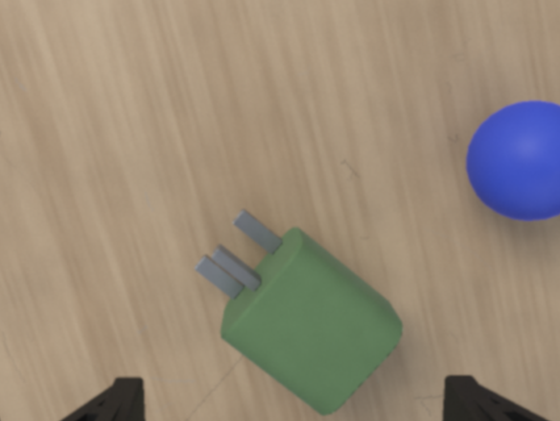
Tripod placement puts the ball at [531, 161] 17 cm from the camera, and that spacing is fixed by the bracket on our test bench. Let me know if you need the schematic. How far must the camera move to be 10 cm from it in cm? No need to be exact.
7 cm

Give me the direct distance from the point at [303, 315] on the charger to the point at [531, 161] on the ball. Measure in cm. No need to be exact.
around 8 cm

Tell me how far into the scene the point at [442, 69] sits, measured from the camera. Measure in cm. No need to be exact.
around 20 cm

